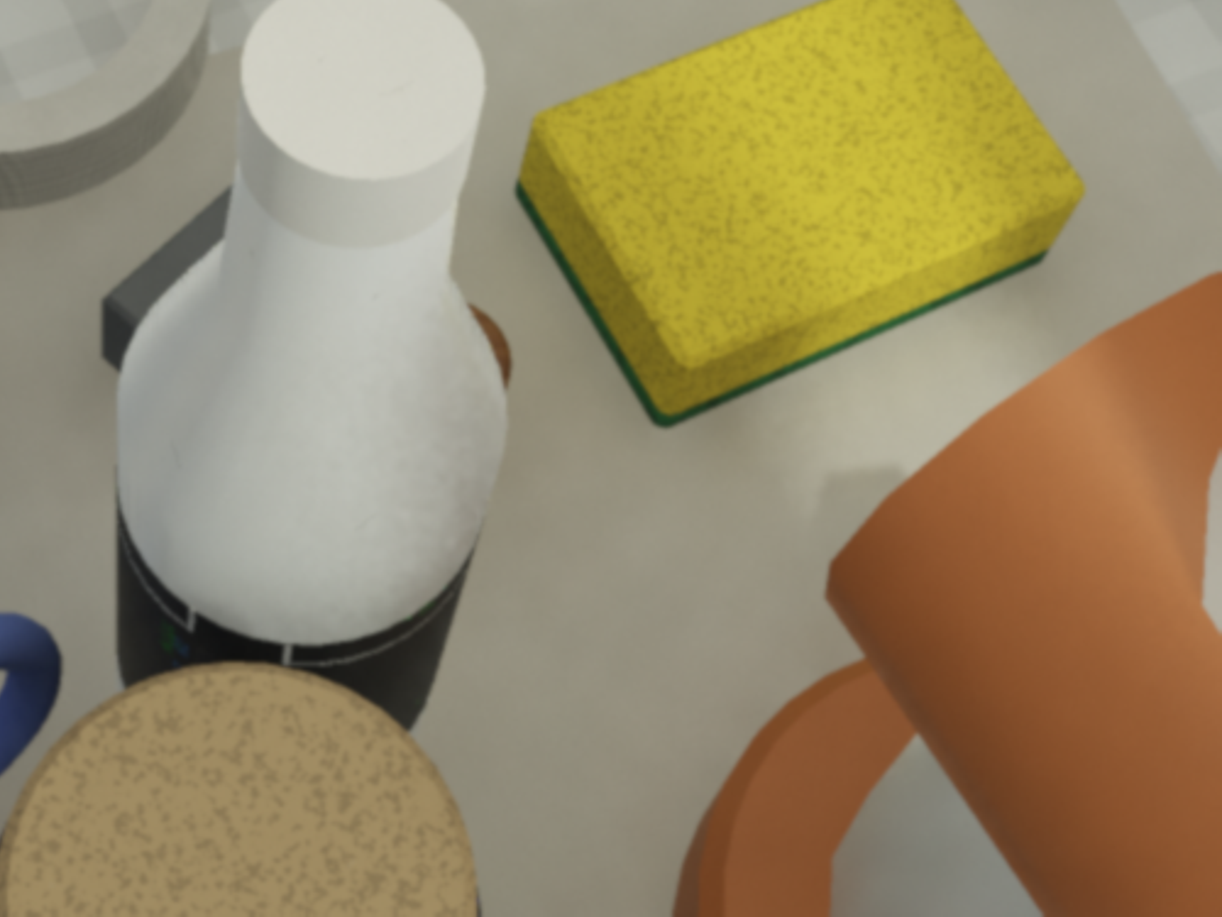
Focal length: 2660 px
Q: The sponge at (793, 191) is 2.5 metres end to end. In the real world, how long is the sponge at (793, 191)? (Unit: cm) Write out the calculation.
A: 2.5 metres can't be right, so I'll go by the picture.
Depth ≈ 57.9 cm
Edge pixels: (569, 285), (1016, 86)
Size in the image = √((1016 - 569)² + (285 - 86)²) = 489 px
Physical size = depth × size in the image / focal length = 57.9 × 489 / 2660 = 10.6 cm
